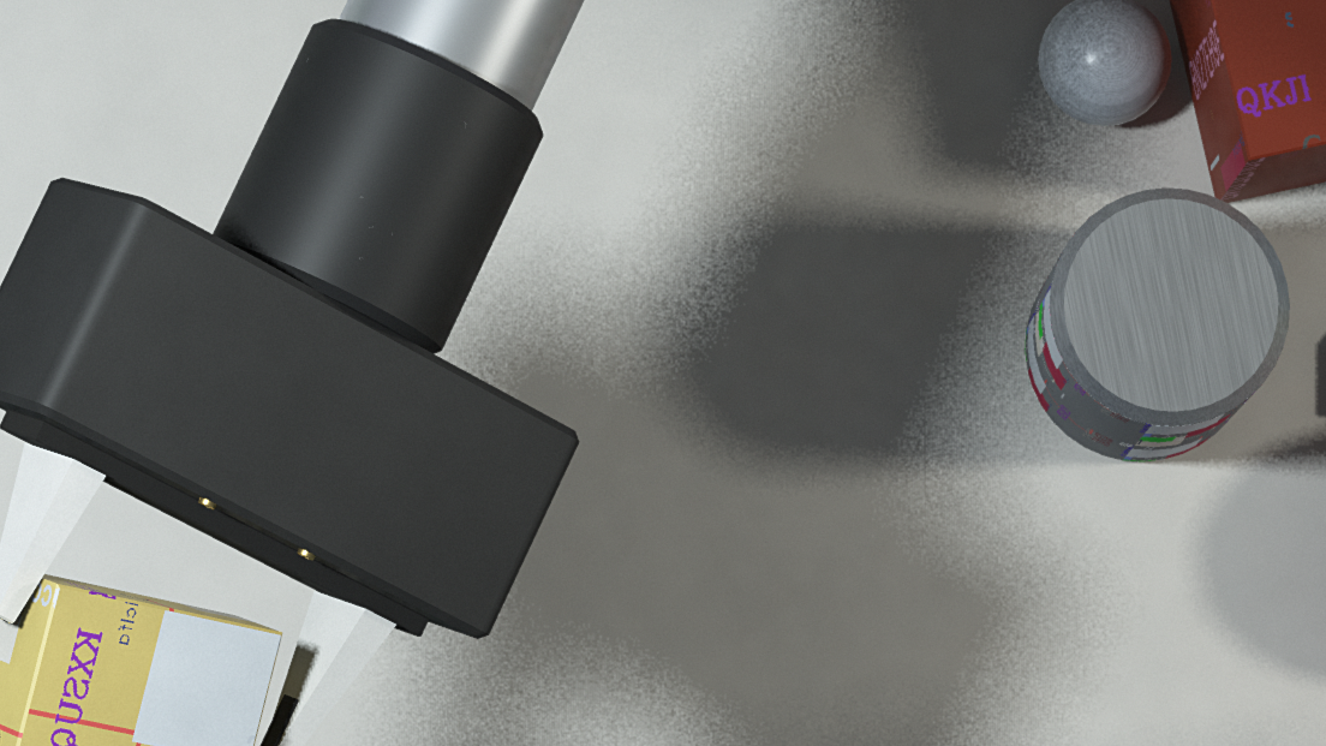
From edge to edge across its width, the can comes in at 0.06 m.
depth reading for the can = 1.63 m
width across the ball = 0.03 m
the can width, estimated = 0.06 m
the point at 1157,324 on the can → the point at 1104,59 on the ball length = 0.1 m
